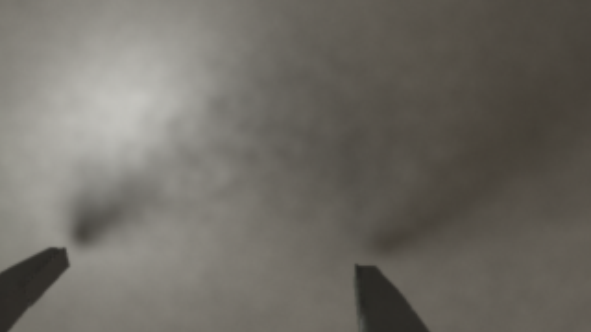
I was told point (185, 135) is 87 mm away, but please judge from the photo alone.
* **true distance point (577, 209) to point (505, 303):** 47 mm
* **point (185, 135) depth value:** 137 mm
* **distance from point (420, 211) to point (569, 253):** 68 mm
